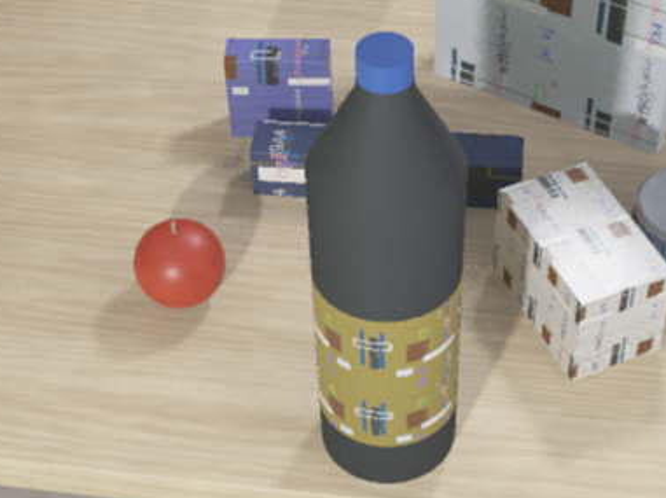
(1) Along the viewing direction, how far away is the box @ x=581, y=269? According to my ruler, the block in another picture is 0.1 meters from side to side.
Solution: approx. 0.946 meters
